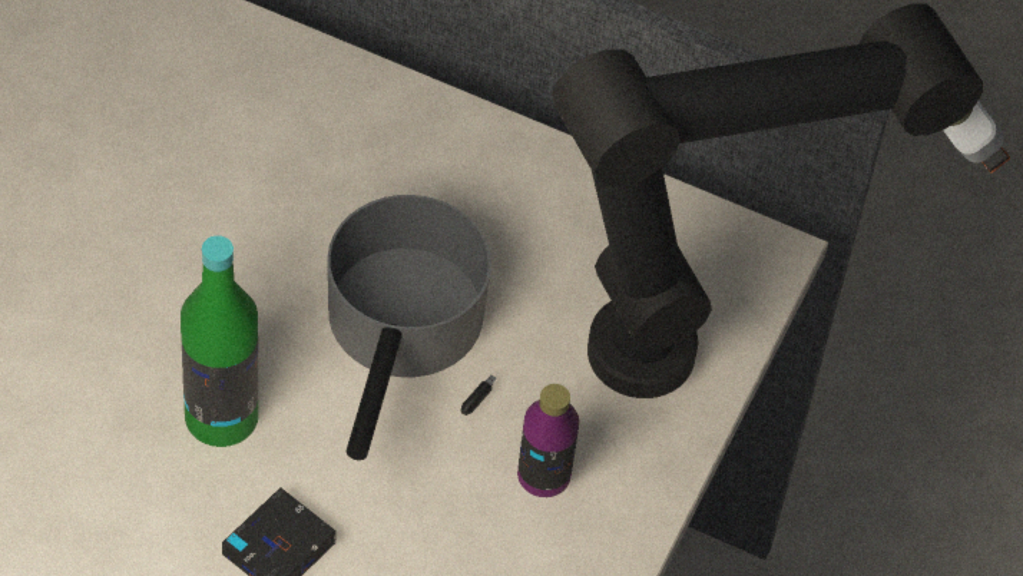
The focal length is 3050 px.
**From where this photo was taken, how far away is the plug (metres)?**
Around 3.17 m.

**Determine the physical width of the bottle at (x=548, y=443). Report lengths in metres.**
Close to 0.05 m.

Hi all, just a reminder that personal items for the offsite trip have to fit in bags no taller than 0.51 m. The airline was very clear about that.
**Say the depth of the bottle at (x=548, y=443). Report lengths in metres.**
3.04 m.

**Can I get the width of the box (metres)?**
Roughly 0.09 m.

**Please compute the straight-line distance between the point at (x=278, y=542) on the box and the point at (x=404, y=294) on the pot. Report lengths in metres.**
I'd say 0.34 m.

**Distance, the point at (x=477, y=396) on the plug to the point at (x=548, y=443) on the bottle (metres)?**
Around 0.16 m.

